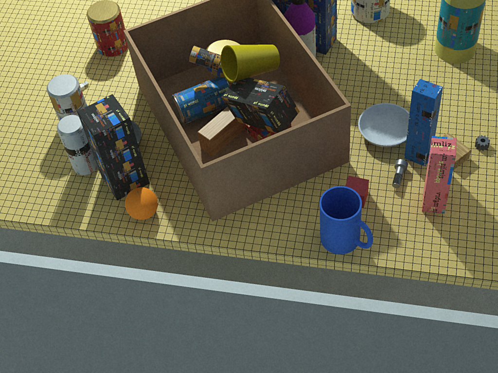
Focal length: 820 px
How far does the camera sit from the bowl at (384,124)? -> 1.69 m.
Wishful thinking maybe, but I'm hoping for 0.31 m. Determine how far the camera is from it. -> 1.69 m.
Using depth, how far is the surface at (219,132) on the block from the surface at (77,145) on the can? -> 0.28 m.
